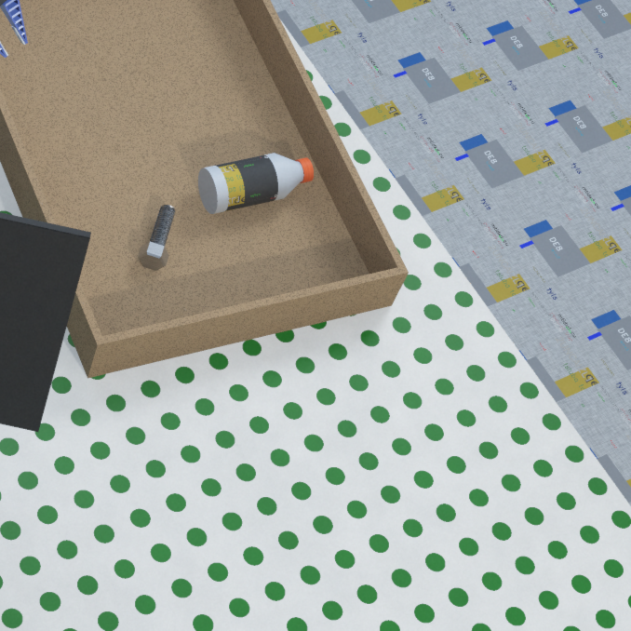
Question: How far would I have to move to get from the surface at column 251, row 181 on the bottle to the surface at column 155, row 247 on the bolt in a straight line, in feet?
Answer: 0.5 ft

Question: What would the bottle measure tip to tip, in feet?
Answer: 0.5 ft

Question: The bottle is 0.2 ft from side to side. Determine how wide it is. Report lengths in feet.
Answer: 0.2 ft

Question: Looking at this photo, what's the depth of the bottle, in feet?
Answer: 9 ft

